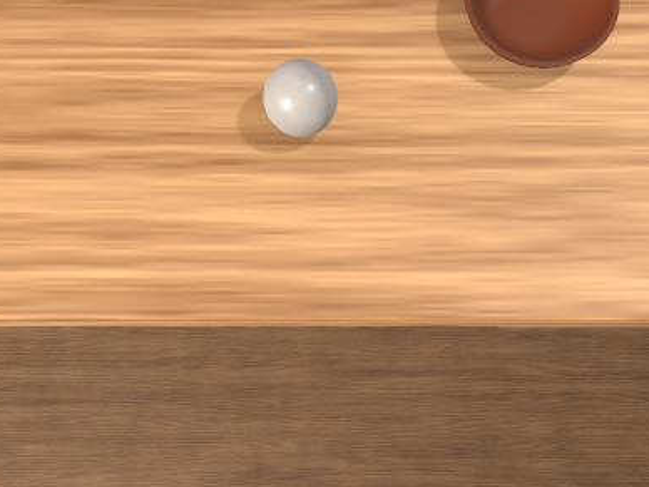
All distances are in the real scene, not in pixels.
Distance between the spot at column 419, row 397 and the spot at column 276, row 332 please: Roughly 26 cm.
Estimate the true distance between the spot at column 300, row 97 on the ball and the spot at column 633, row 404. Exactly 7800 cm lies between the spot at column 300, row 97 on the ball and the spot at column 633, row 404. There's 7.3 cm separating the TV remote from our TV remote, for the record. 7800 cm can't be right. It looks like about 93.7 cm.
